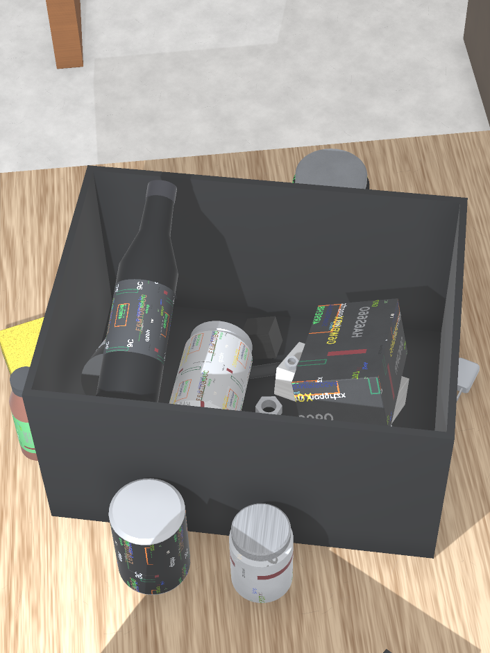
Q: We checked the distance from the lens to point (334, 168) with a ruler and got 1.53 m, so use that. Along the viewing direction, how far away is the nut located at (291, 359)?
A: Around 1.41 m
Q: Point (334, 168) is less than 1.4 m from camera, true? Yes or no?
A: No
